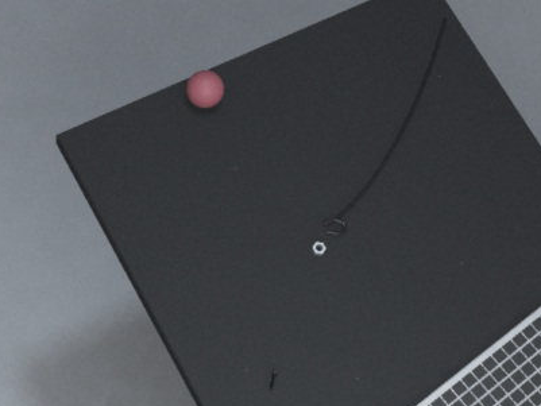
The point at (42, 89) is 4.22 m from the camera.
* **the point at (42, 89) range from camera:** 4.22 m
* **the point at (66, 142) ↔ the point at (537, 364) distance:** 0.98 m
